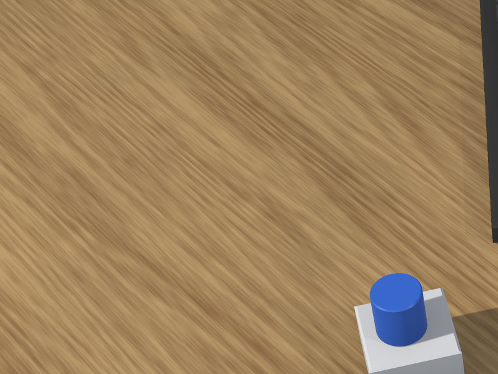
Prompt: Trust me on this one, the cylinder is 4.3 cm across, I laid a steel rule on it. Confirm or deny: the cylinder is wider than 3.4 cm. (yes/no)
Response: Yes

